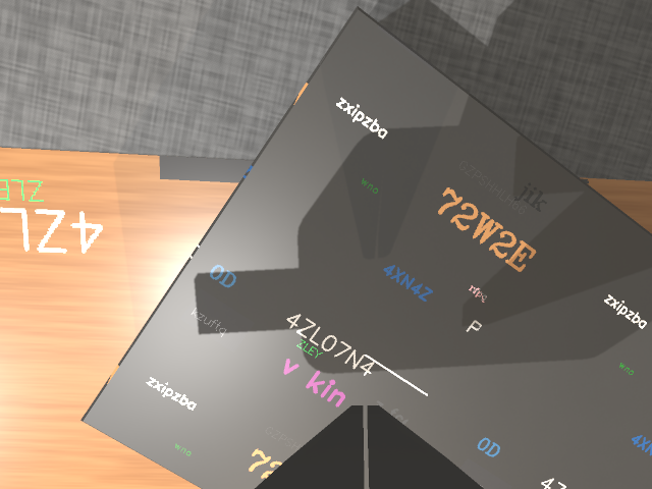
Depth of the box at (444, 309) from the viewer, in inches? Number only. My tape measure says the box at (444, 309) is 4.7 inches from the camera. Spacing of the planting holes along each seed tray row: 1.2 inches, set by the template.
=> 4.7
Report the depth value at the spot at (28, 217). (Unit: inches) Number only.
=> 6.1
